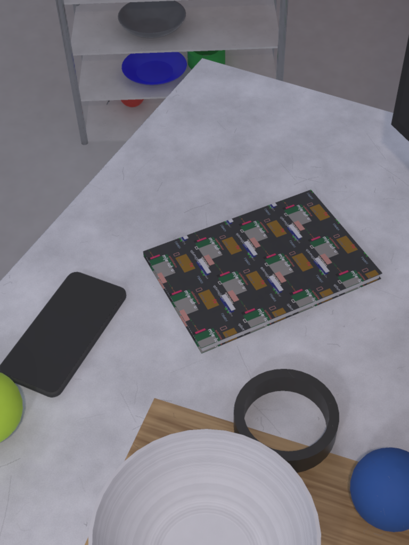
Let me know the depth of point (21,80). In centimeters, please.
around 243.3 centimeters
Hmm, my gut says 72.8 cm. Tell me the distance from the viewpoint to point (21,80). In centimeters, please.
around 243.3 centimeters
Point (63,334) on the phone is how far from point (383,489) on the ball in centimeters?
around 34.6 centimeters
